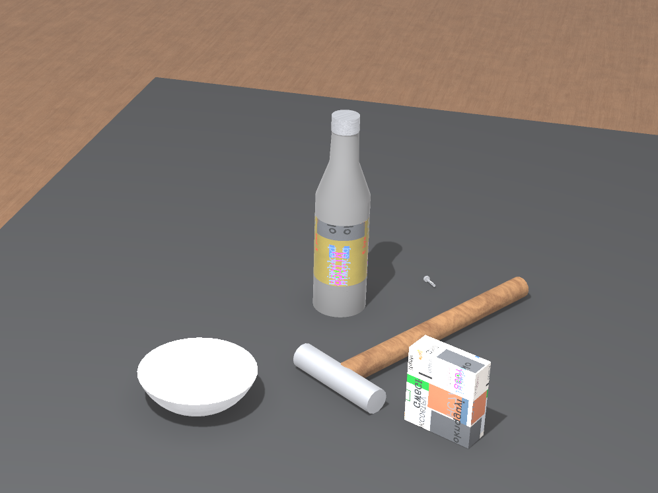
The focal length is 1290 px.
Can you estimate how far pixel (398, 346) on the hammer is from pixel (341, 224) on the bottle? 14 cm
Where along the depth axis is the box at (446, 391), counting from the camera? 122 cm
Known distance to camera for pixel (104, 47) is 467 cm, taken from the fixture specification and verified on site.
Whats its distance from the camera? 467 cm
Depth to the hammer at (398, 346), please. 134 cm
